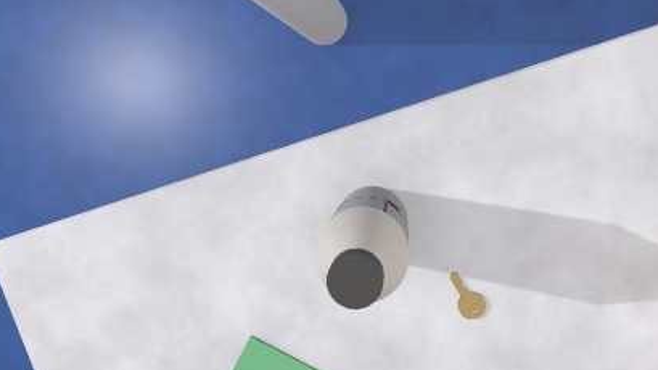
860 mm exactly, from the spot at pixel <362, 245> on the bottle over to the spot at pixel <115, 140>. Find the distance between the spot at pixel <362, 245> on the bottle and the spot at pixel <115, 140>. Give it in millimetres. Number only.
860
